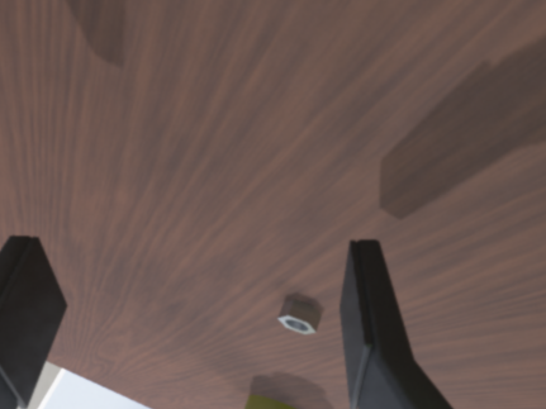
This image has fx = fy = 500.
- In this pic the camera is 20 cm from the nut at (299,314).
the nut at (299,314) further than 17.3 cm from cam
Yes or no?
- yes
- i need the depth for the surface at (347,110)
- The depth at the surface at (347,110) is 10.6 cm.
